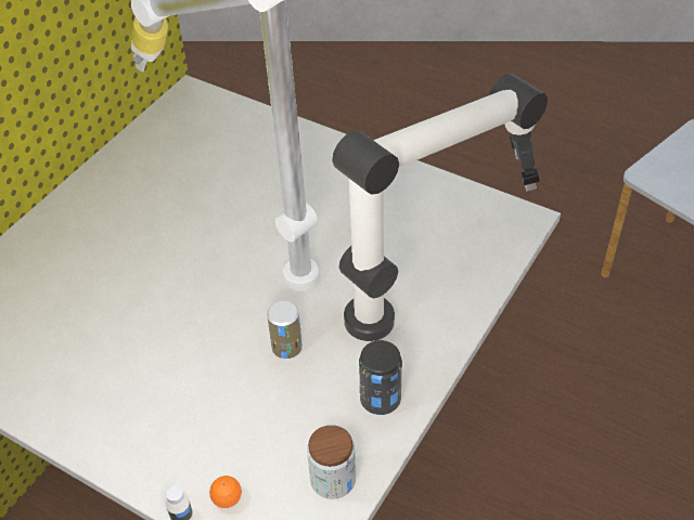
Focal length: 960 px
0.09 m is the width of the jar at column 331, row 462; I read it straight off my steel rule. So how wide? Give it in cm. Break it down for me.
True span ≈ 9.0 cm (as stated)
There's nothing to calculate: the width is 9.0 cm.
